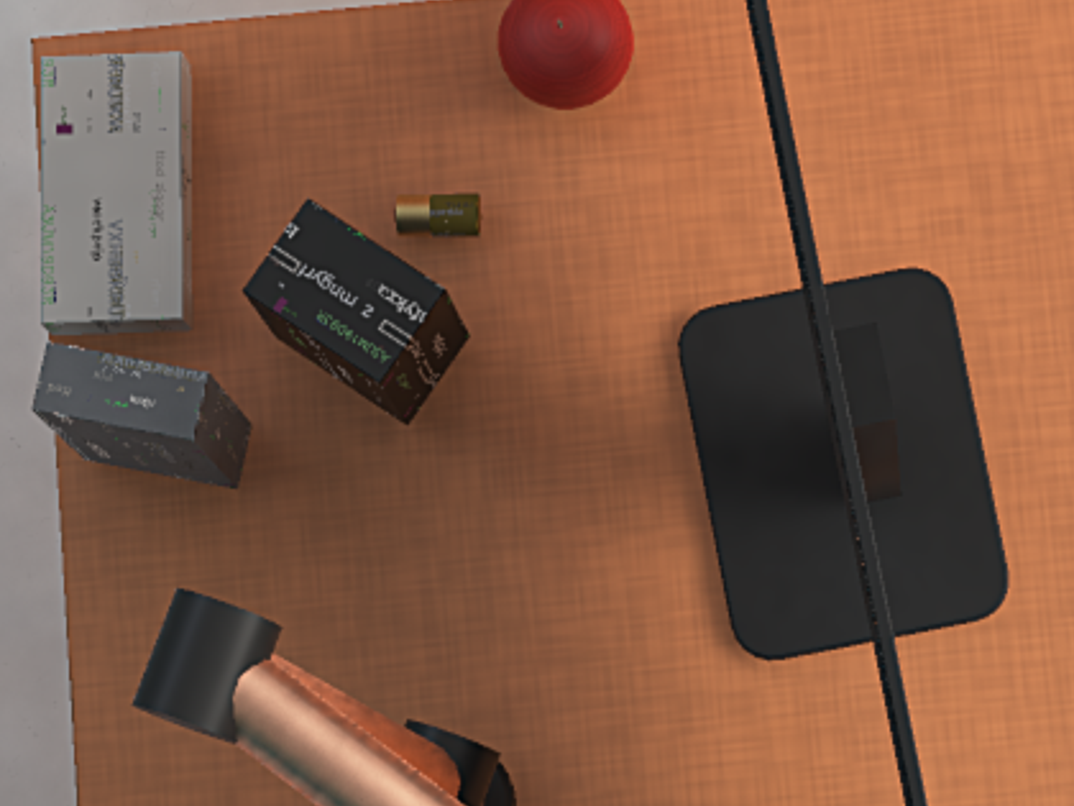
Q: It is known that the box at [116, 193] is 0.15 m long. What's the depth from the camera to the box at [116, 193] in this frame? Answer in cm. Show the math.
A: True size = 15.0 cm (as stated)
Edges: (116, 55), (116, 331)
Size in the image = 331 - 55 = 276 px
Focal length ≈ 4870 px
Depth = focal length × true size / size in the image = 4870 × 15.0 / 276 = 264.7 cm
